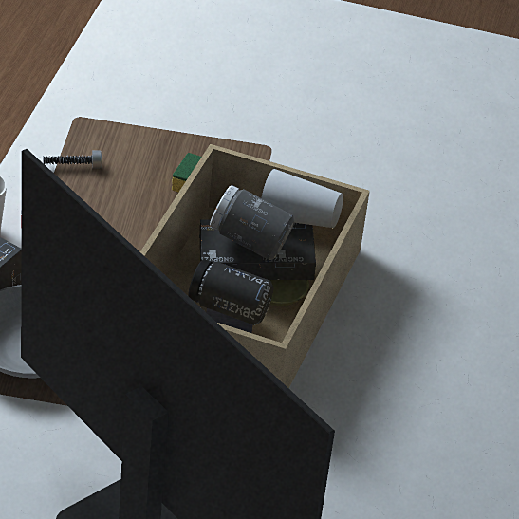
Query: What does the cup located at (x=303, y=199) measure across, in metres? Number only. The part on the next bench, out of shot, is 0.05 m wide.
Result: 0.07
